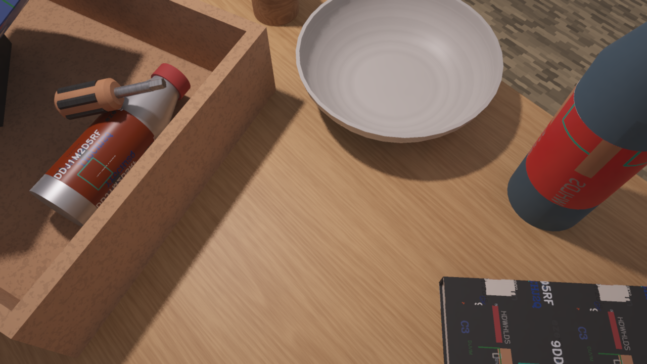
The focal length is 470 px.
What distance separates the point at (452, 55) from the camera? About 0.425 meters.
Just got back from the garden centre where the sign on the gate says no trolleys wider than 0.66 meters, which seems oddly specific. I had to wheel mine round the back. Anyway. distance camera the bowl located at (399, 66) About 0.43 meters.
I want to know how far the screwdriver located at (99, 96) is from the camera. About 0.335 meters.
